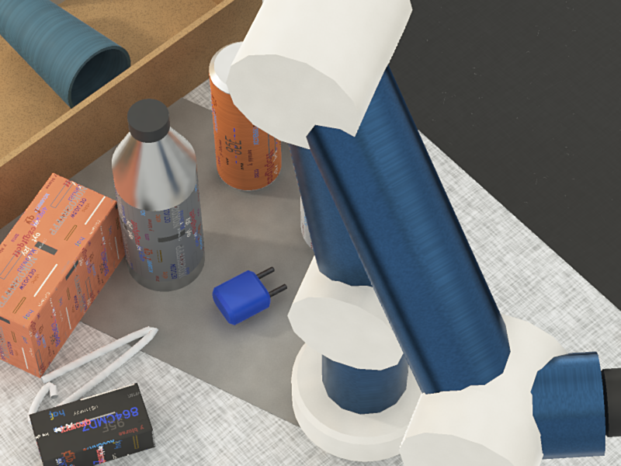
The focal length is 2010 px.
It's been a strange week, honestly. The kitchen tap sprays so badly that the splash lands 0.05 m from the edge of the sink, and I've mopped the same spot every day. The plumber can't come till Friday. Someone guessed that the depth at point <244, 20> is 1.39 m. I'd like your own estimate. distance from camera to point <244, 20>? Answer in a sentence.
The camera sees point <244, 20> at a depth of 1.68 m.
